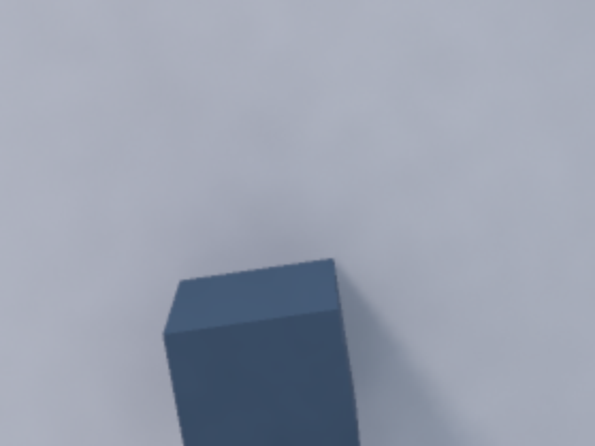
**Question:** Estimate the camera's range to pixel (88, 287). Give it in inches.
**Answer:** 10.1 inches

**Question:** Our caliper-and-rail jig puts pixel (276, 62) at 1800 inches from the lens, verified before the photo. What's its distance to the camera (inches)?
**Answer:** I think there's been a mix-up: it looks like 9.6 inches, not 1800 inches.

